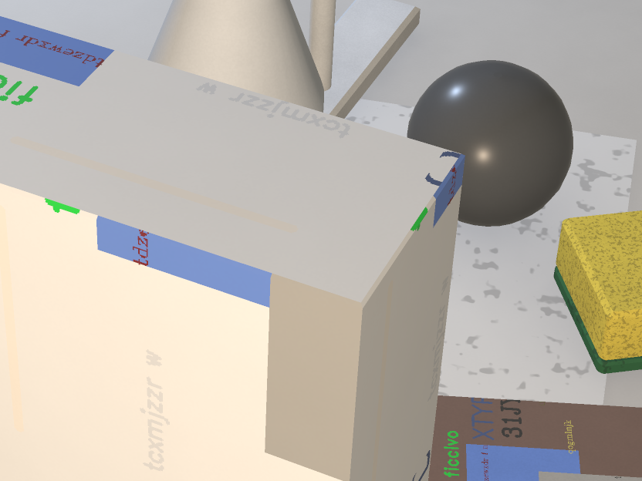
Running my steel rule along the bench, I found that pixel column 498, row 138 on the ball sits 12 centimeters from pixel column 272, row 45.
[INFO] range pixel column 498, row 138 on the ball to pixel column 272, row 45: 12 centimeters
